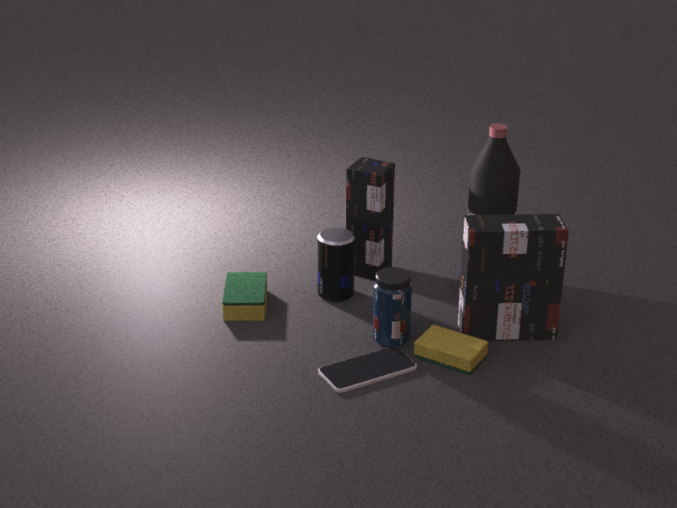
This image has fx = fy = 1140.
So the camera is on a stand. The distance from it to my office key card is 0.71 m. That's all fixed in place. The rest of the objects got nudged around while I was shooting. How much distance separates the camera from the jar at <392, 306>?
1.88 m
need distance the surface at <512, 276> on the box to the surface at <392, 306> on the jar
0.2 m
